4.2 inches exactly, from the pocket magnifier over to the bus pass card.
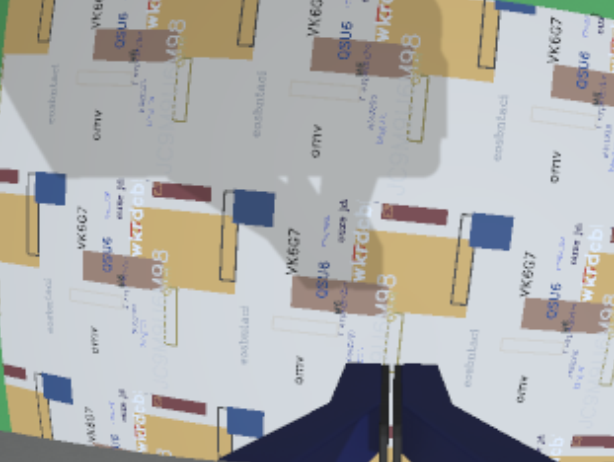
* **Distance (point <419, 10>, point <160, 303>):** 5 inches
